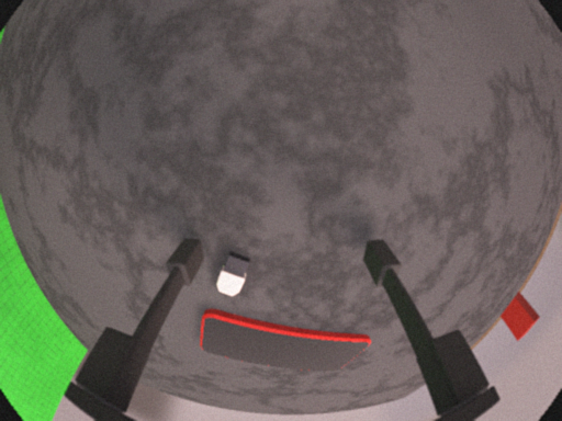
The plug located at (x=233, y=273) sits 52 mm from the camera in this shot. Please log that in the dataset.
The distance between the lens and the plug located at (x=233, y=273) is 52 mm.
